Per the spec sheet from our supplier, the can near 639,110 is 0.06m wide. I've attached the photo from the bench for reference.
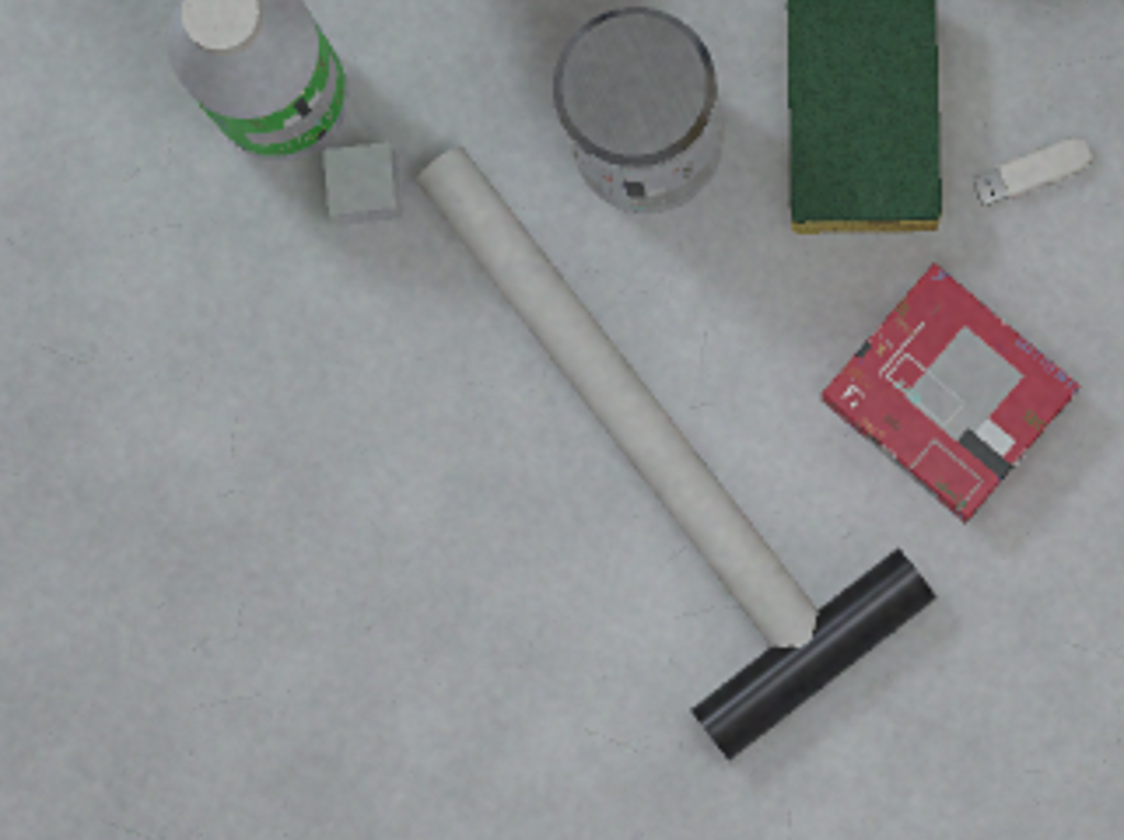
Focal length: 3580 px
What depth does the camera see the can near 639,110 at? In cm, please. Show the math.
Actual size = 6.0 cm (your figure)
Endpoints: (565, 129), (714, 92)
Size in pixels = sqrt((714 - 565)^2 + (129 - 92)^2) = 154 px
Distance from the camera = focal length * actual size / size in pixels = 3580 * 6.0 / 154 = 139.5 cm
